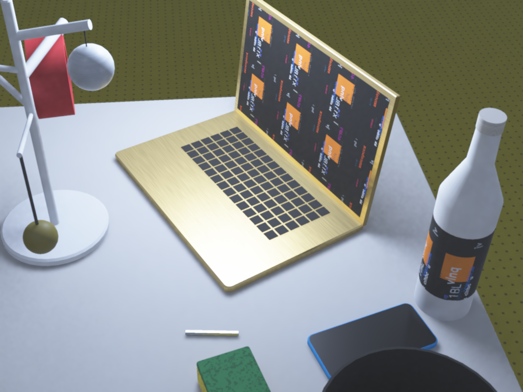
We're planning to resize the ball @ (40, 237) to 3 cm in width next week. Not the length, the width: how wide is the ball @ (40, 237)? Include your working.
Depth: about 83.6 cm
Edge pixels: (22, 237), (58, 237)
Size in pixels = 58 - 22 = 36 px
Focal length: about 730 px
Actual size = depth * size in pixels / focal length = 83.6 * 36 / 730 = 4.1 cm
